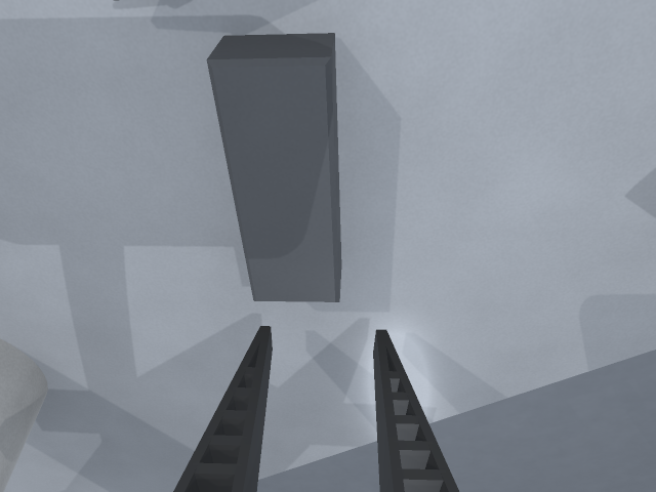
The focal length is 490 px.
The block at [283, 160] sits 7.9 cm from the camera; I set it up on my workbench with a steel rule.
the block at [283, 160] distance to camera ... 7.9 cm
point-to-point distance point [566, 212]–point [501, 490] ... 147 cm
